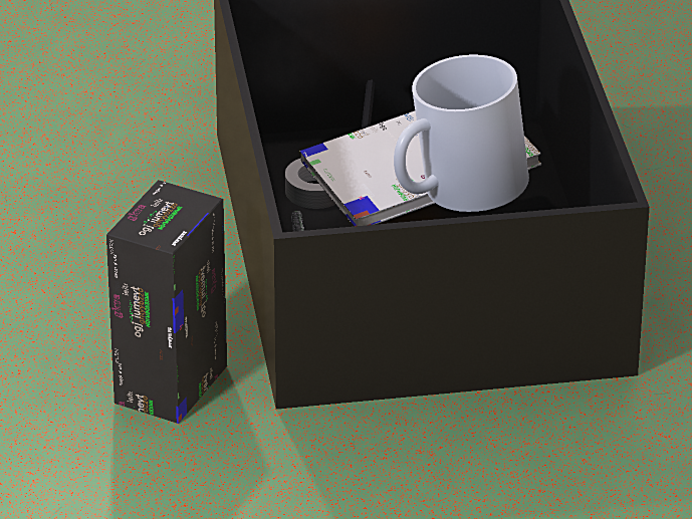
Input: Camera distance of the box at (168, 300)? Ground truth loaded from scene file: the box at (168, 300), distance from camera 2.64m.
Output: 2.64m
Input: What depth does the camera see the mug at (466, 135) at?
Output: ~2.73m
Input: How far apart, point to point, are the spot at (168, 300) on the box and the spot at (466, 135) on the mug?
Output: ~0.29m
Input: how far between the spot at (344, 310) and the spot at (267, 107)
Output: ~0.4m
